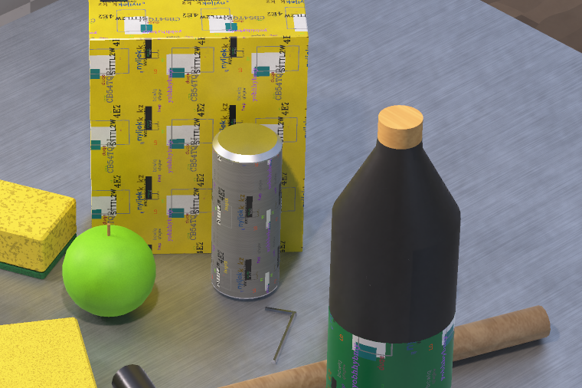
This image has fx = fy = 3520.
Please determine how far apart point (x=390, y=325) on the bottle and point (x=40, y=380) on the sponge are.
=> roughly 0.3 metres
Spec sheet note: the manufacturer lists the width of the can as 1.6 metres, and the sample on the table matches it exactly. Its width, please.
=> That 1.6 metres doesn't fit this picture. I'd estimate 0.05 metres.
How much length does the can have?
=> roughly 0.14 metres
